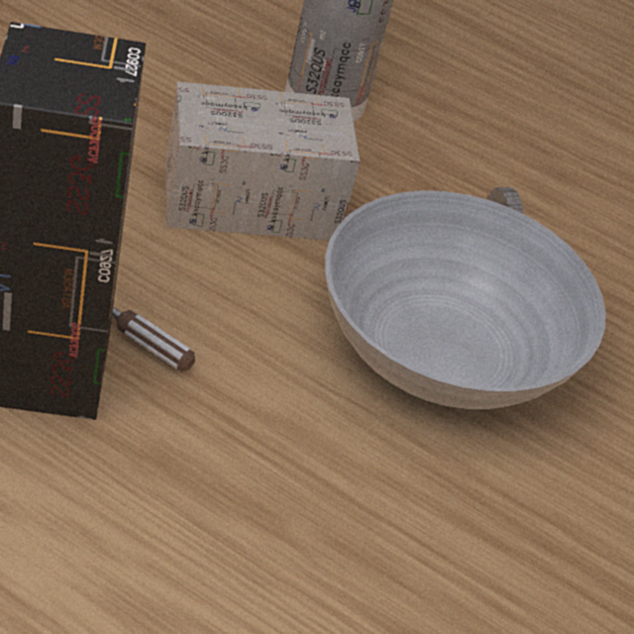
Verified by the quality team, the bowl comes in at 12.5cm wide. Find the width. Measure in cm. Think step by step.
True size = 12.5 cm (from the question)
So the width is 12.5 cm.
